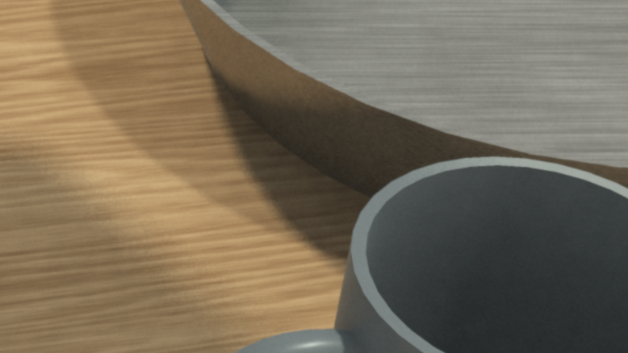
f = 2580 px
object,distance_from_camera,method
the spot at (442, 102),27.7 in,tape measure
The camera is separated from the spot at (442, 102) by 27.7 in.
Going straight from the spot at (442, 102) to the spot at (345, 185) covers 1.8 in.
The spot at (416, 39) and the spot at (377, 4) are 0.7 in apart.
